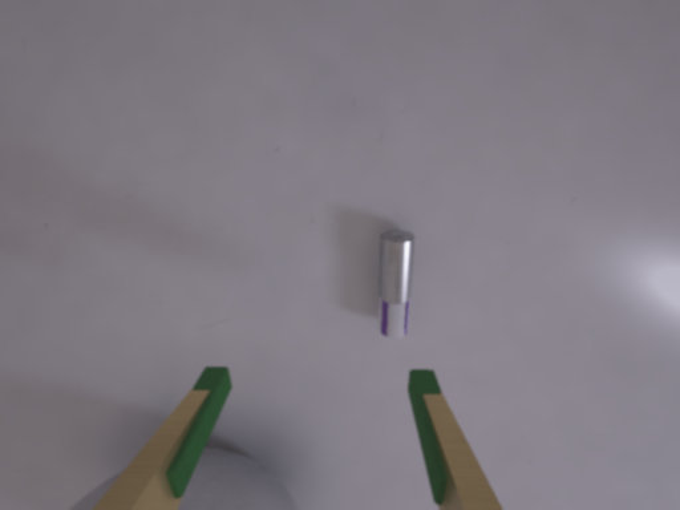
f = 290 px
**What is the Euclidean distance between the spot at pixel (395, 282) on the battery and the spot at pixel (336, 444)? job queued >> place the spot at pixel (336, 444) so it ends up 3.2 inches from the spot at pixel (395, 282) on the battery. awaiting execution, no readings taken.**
From the spot at pixel (395, 282) on the battery to the spot at pixel (336, 444) it is 5.5 inches.

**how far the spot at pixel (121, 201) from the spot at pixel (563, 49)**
The 3D distance between the spot at pixel (121, 201) and the spot at pixel (563, 49) comes to 7.1 inches.

